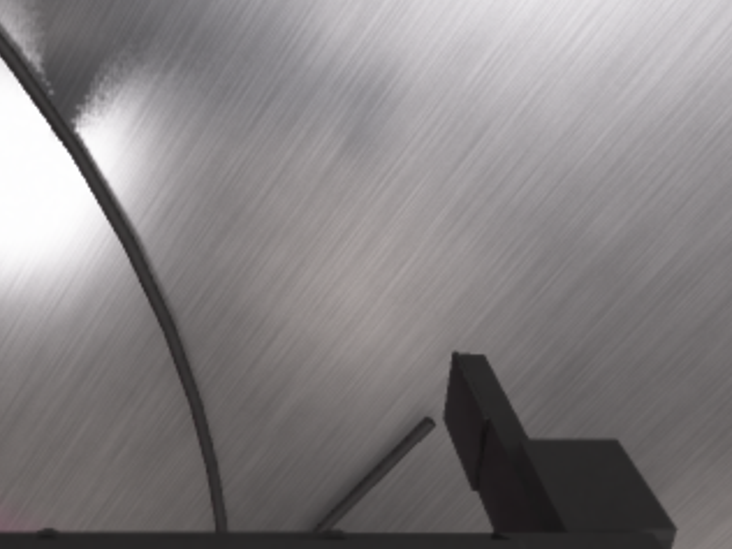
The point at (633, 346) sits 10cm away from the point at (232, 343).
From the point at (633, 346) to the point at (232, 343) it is 10cm.
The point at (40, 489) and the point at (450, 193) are 13cm apart.
